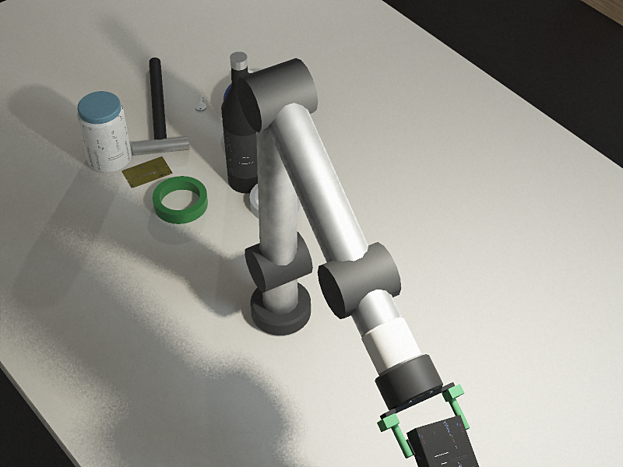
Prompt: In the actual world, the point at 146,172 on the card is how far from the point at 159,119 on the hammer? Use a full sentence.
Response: Between the point at 146,172 on the card and the point at 159,119 on the hammer, the distance is 0.13m.

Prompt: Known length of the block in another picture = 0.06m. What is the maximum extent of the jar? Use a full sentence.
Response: The span of the jar along its longest direction is 0.16m.

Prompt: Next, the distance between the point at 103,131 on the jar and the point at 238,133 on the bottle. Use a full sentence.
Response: From the point at 103,131 on the jar to the point at 238,133 on the bottle it is 0.27m.

